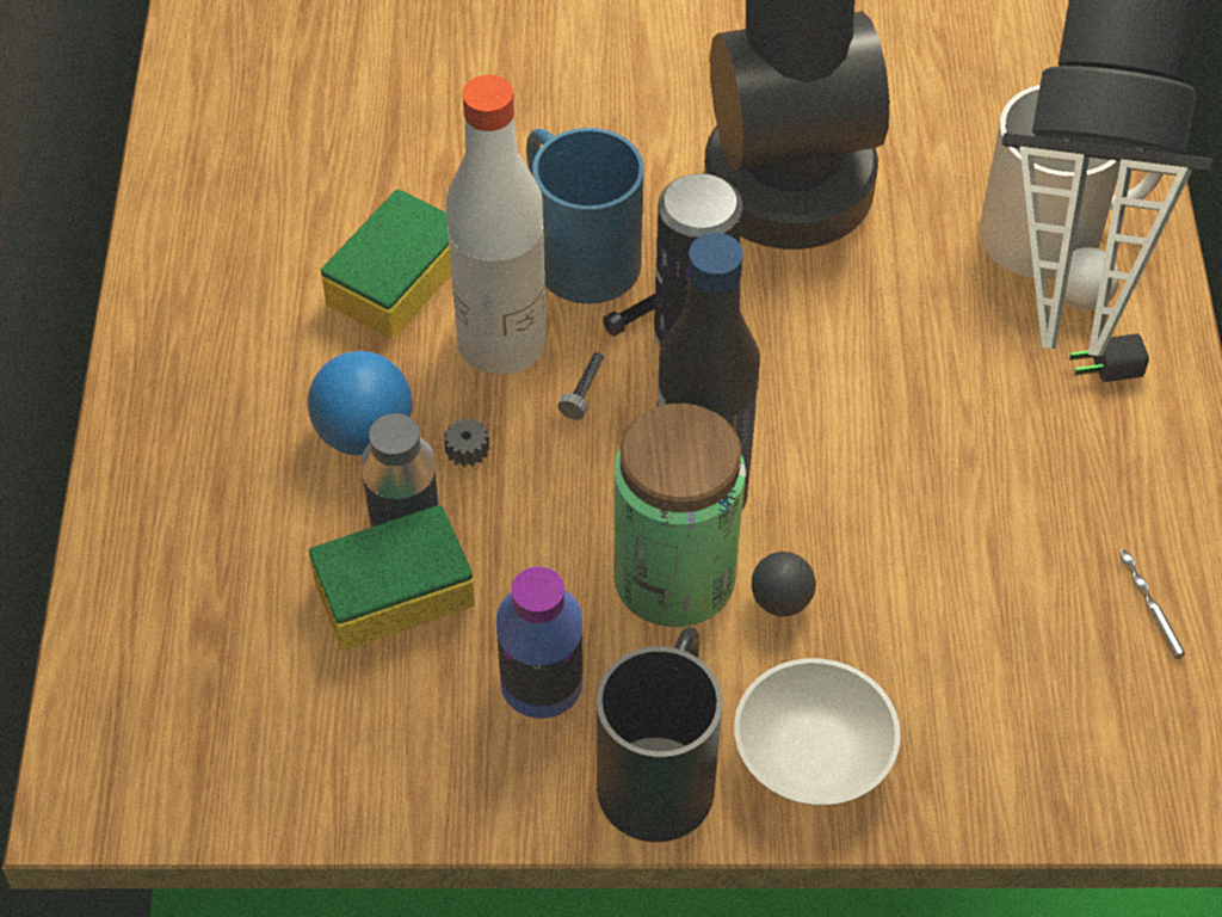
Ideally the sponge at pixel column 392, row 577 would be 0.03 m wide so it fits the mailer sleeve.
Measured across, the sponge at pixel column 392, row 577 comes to 0.09 m.
